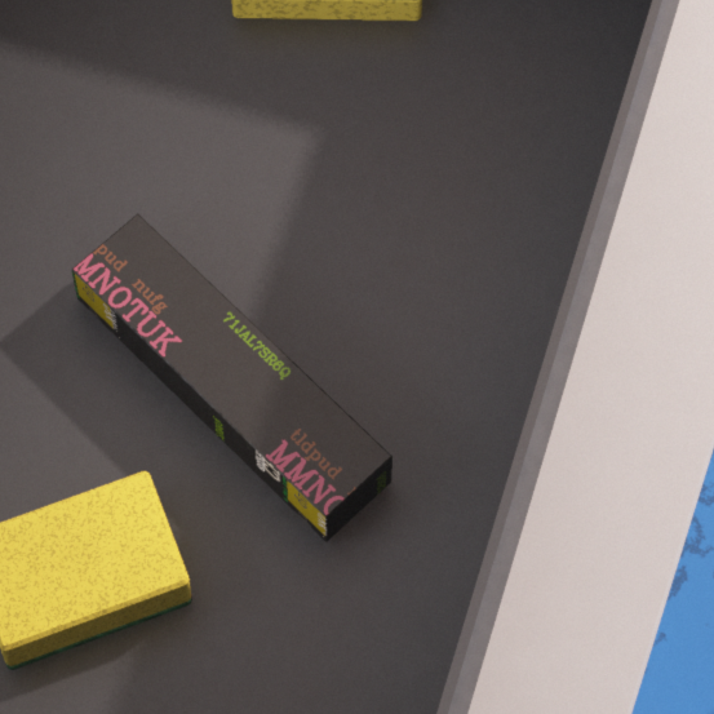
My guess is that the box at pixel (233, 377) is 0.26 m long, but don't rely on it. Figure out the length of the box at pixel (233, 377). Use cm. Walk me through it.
Distance from the camera ~ 138.4 cm
Edge pixels: (99, 245), (365, 505)
Apparent size = sqrt((365 - 99)**2 + (505 - 245)**2) = 372 px
Focal length ~ 2710 px
Physical size = distance from the camera * apparent size / focal length = 138.4 * 372 / 2710 = 19.0 cm
